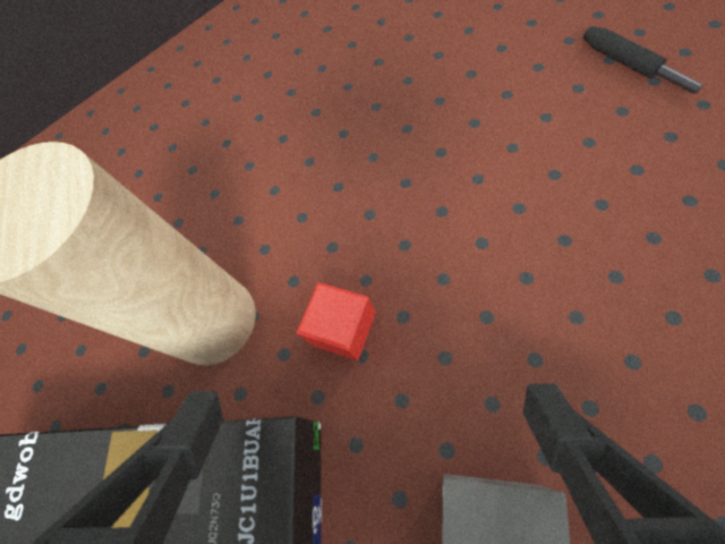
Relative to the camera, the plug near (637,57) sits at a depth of 17.3 centimeters.
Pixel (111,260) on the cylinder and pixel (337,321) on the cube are 6.8 centimeters apart.
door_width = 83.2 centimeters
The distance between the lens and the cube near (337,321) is 13.7 centimeters.
